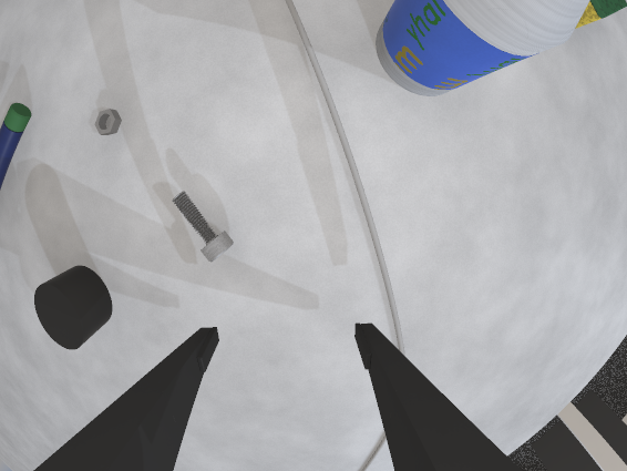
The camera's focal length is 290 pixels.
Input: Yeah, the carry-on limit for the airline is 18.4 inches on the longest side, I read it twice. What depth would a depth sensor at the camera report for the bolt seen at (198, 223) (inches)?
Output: I'd say 5 inches.
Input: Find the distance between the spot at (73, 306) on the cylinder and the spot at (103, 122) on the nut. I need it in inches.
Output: Roughly 3.9 inches.
